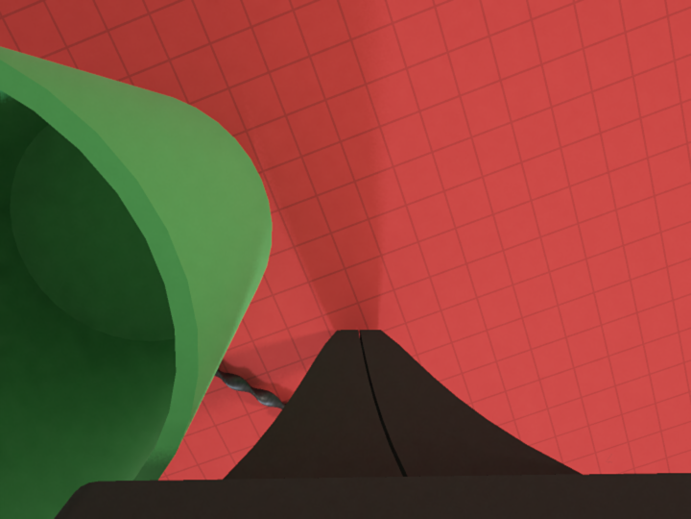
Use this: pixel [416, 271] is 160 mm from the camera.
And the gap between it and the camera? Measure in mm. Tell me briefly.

From what you told me, 160 mm.

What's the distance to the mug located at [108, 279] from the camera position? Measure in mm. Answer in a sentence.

It's 152 mm away.

